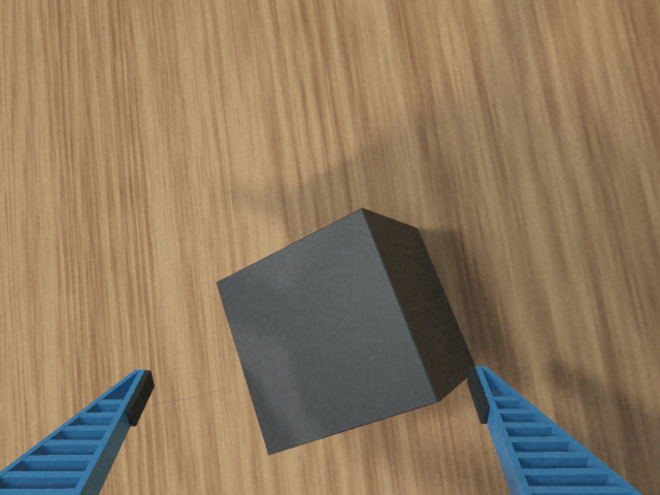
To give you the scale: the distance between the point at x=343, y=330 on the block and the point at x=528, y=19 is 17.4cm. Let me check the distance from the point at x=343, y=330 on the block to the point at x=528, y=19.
17.4cm
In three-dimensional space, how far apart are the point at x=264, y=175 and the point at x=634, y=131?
19.1cm
